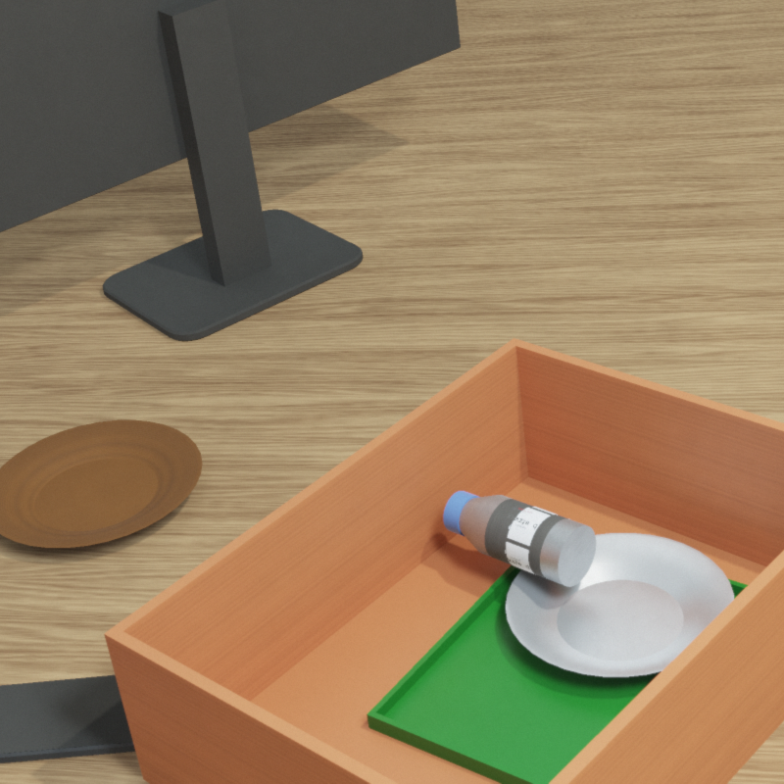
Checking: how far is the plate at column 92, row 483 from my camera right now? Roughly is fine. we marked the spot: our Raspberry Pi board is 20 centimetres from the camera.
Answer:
Approximately 136 centimetres.
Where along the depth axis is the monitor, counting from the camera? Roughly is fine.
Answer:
Approximately 151 centimetres.
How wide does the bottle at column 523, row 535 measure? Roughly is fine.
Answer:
Approximately 4 centimetres.
